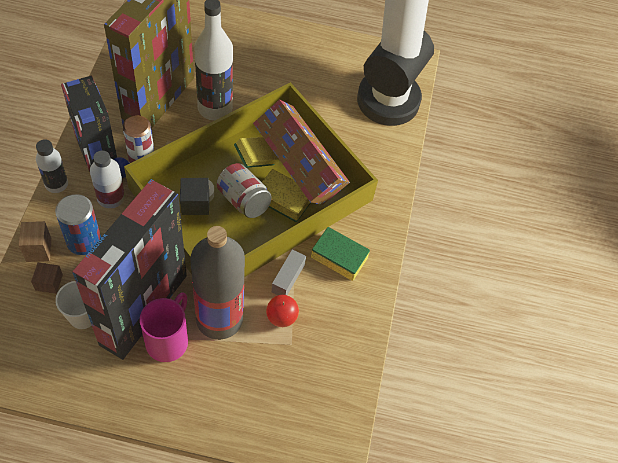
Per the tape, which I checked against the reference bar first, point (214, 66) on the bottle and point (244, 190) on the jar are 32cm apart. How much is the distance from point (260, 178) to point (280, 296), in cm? Around 36cm.
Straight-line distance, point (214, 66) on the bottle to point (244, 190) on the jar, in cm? 32cm.
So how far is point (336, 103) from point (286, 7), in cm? Around 190cm.
